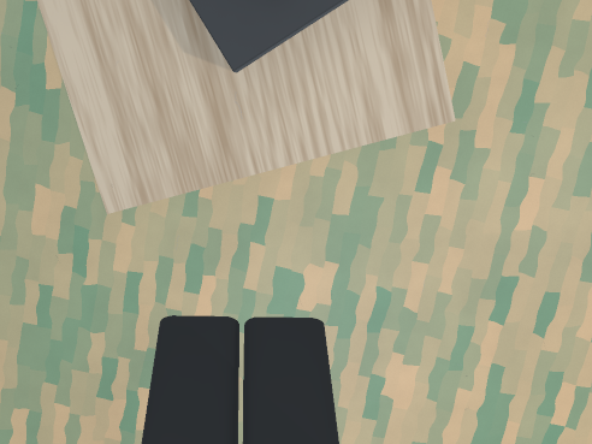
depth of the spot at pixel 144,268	400 mm.
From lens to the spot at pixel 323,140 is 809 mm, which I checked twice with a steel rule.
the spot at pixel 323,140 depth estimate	809 mm.
